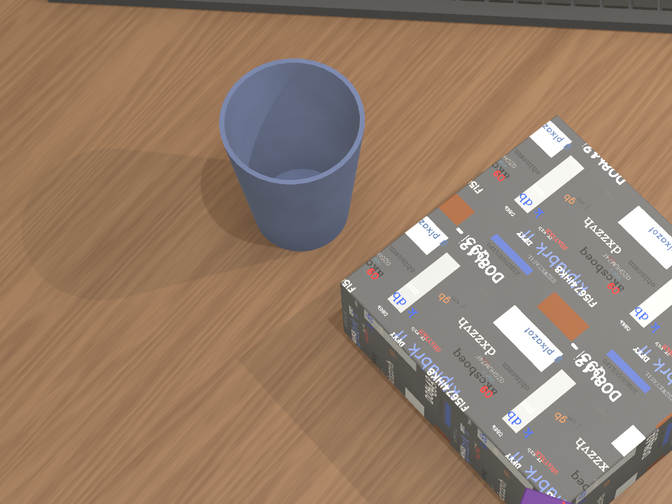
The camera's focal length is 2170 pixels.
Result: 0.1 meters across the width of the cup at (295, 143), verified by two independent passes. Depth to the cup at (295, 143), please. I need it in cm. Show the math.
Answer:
Physical size ≈ 10.0 cm, as given
Edges: (238, 178), (364, 125)
Apparent size = sqrt((364 - 238)^2 + (178 - 125)^2) = 137 px
Depth = focal length * physical size / apparent size = 2170 * 10.0 / 137 = 158.4 cm
